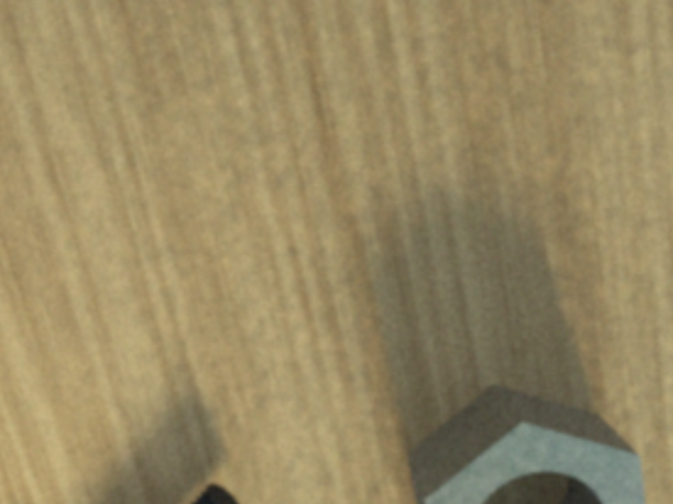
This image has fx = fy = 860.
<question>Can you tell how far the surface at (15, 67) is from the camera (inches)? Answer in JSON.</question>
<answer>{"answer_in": 4}</answer>
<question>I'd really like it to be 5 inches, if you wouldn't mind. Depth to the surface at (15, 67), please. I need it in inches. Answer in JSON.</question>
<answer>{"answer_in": 4}</answer>
